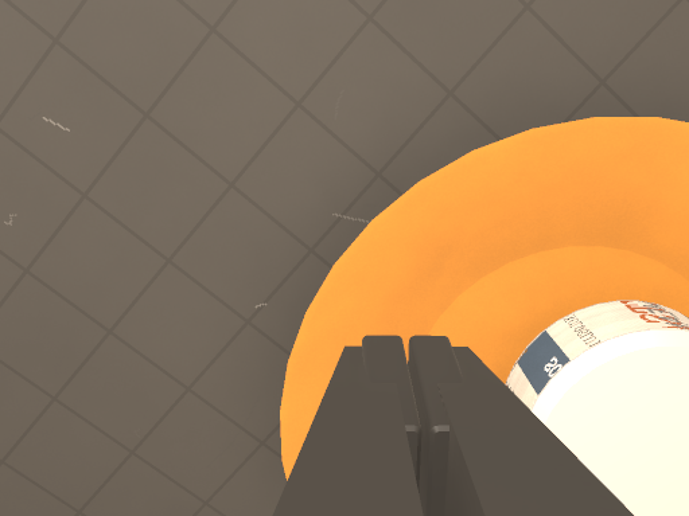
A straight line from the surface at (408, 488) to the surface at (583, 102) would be 189 mm long.
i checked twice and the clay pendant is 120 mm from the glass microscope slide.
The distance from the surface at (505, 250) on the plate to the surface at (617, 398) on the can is 60 mm.
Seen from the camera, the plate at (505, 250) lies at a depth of 225 mm.
